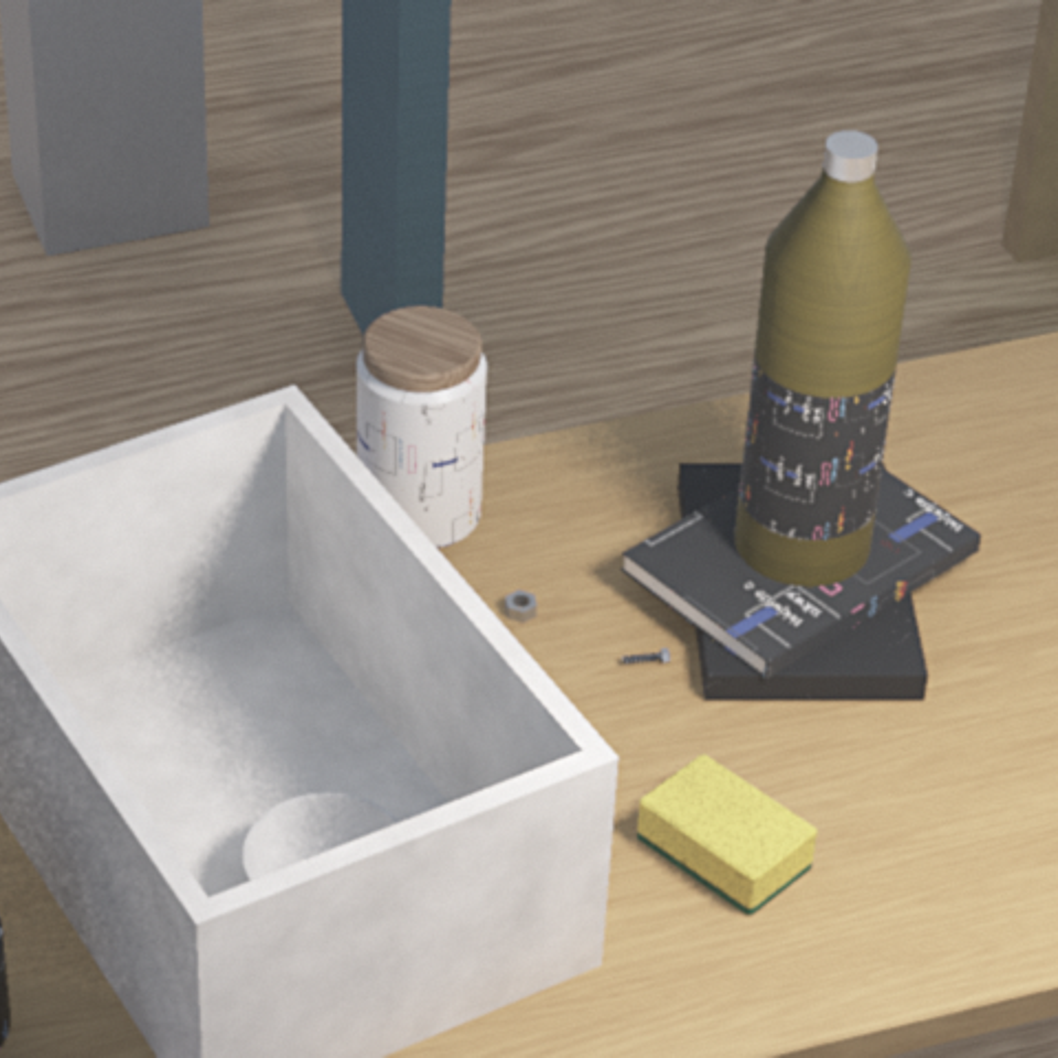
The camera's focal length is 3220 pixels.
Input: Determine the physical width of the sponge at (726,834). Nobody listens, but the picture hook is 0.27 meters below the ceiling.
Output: 0.07 meters.
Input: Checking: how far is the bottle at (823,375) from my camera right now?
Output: 1.96 meters.
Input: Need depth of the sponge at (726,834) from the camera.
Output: 1.92 meters.
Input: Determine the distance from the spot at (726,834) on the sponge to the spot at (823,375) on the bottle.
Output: 0.29 meters.
